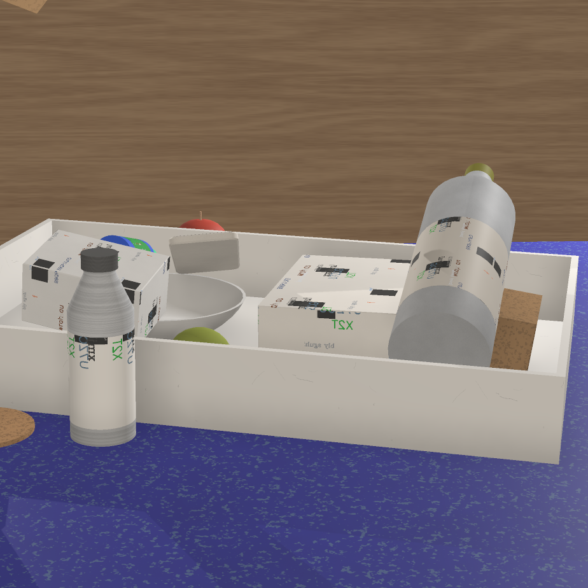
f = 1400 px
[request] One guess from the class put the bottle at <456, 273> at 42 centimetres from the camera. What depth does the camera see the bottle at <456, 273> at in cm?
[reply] 120.8 cm
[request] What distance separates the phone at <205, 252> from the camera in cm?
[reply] 142.2 cm
